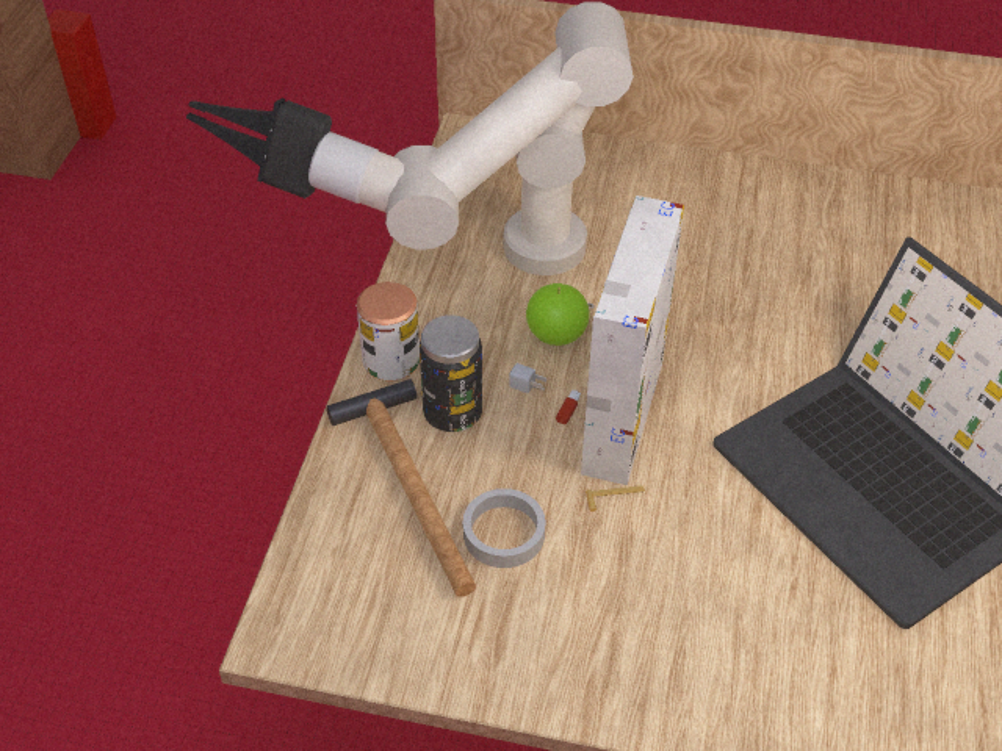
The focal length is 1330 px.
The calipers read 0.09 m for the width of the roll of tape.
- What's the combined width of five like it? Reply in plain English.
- Going by the figure you gave, it's 0.45 m.
